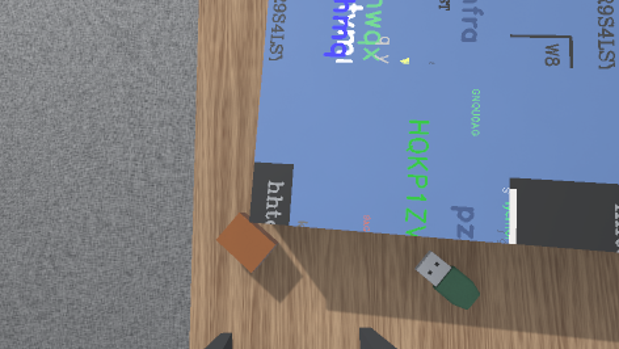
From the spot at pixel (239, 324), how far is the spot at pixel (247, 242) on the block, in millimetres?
46
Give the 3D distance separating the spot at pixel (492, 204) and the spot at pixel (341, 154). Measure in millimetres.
66
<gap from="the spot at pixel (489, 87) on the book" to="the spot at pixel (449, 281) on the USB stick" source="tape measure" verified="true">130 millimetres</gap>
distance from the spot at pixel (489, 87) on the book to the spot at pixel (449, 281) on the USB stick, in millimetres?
130
